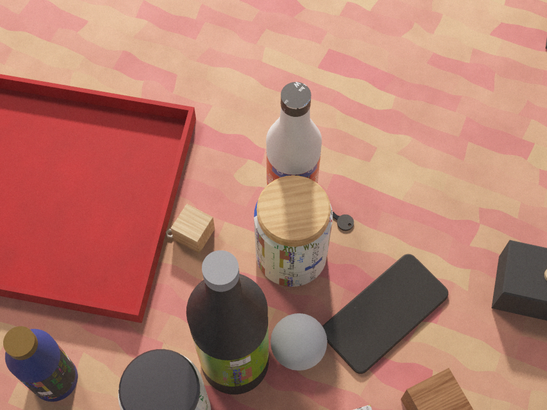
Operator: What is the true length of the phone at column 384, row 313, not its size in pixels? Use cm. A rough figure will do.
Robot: ~15 cm
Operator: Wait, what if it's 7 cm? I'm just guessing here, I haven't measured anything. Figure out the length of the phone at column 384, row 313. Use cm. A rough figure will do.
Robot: ~15 cm
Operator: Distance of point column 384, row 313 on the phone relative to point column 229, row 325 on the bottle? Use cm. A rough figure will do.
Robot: ~28 cm
